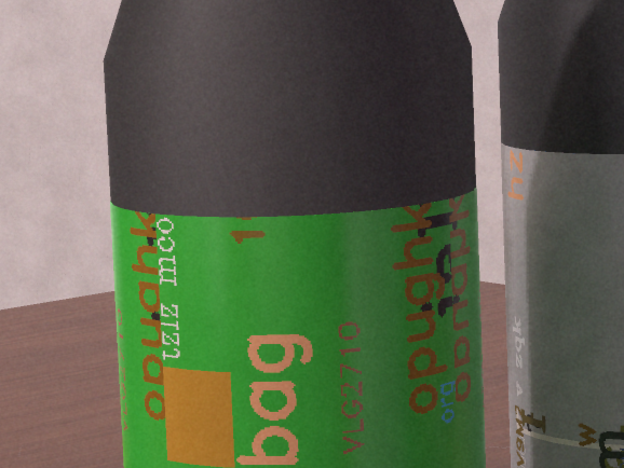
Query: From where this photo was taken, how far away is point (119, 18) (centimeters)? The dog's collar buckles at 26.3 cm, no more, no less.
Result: Around 37.9 cm.
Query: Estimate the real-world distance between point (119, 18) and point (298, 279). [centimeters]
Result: Estimated: 5.3 cm.
